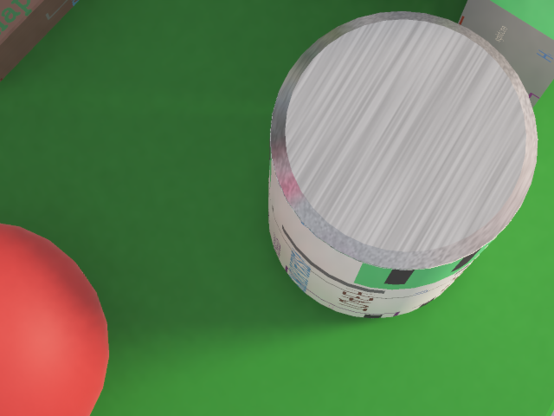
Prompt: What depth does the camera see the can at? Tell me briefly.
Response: Maybe 33.6 cm.

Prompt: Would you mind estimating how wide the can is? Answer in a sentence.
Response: I'd put it at 7.2 cm.

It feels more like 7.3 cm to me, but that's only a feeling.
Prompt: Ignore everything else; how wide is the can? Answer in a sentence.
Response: It's about 7.2 cm across.

